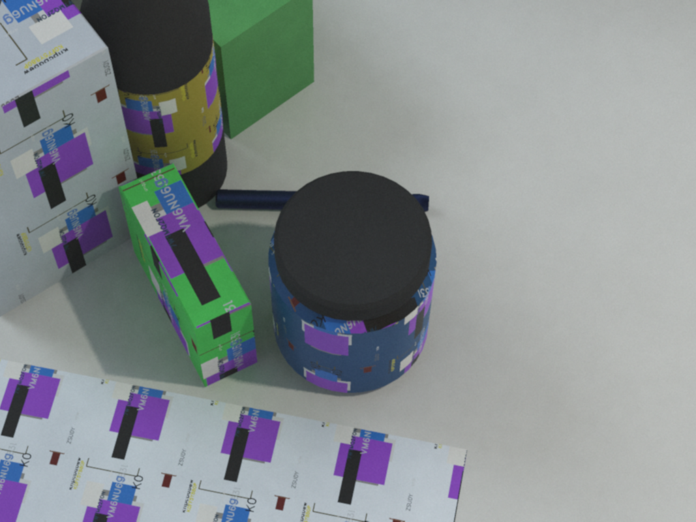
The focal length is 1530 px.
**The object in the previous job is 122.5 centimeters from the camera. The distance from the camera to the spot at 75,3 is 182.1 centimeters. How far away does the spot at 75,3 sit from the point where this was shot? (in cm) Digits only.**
182.1

